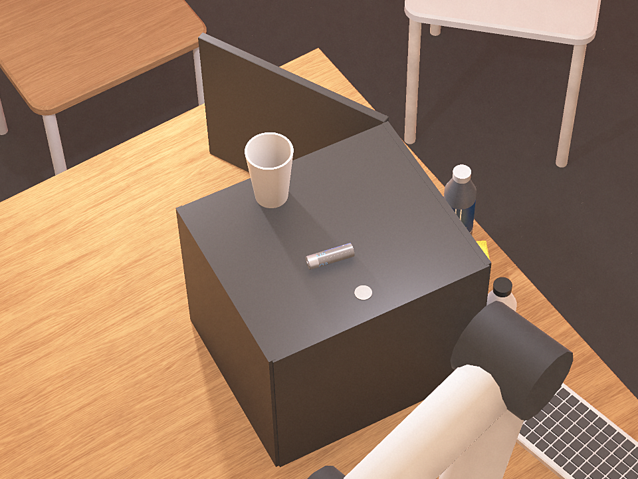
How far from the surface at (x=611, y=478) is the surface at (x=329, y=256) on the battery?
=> 0.56m
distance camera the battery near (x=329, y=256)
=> 2.44m
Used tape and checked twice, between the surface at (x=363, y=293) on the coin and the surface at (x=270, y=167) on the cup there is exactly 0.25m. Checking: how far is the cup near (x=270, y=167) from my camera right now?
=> 2.49m
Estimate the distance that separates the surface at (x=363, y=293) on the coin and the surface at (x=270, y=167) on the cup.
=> 0.25m
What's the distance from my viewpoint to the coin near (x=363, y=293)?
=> 2.39m
